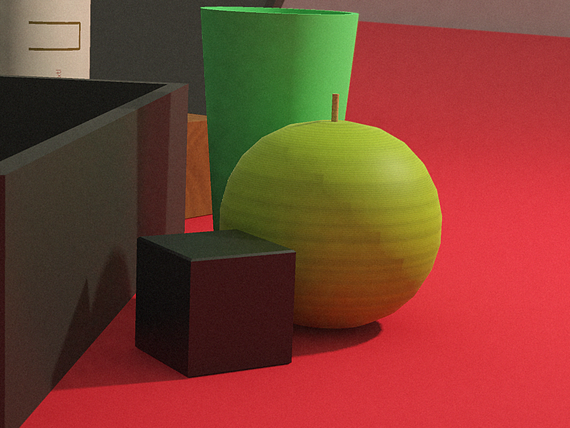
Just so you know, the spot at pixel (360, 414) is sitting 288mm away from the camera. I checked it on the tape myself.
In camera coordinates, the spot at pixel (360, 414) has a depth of 288mm.
